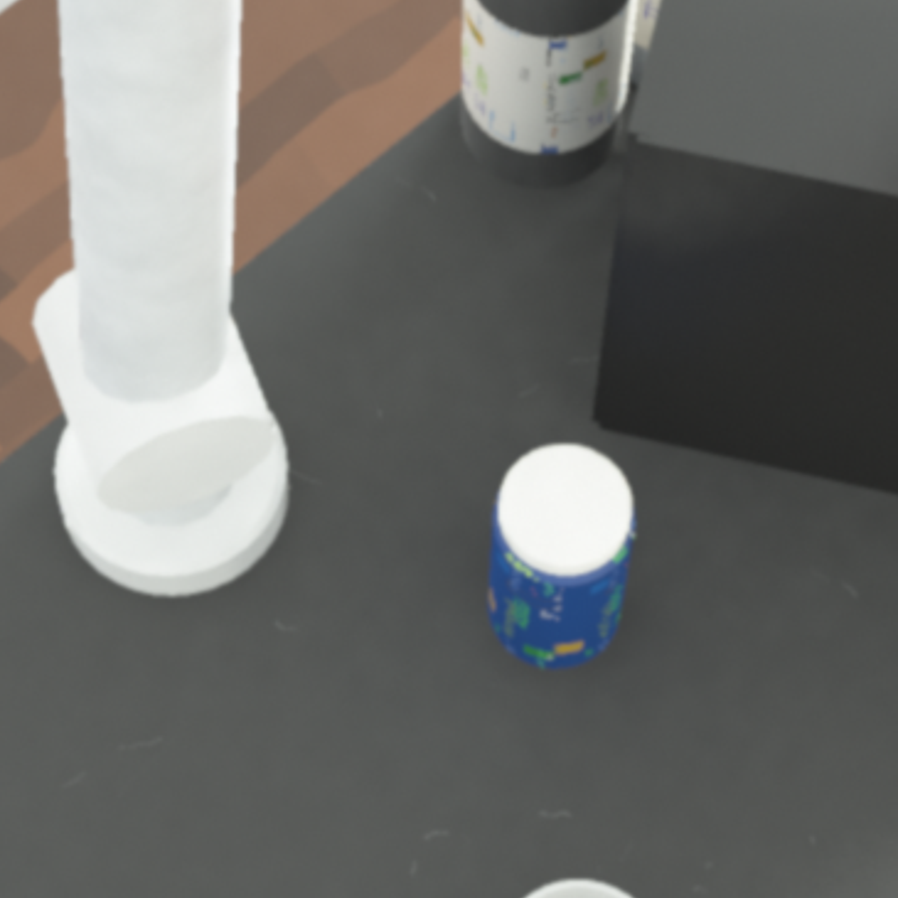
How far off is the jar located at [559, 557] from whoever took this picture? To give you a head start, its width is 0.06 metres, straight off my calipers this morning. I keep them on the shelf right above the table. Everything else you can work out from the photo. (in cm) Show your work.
True size ≈ 6.0 cm, as given
Edge pixels: (493, 553), (628, 560)
Size in the image = √((628 - 493)² + (560 - 553)²) = 135 px
Focal length ≈ 2980 px
Distance from the camera = focal length × true size / size in the image = 2980 × 6.0 / 135 = 132.4 cm
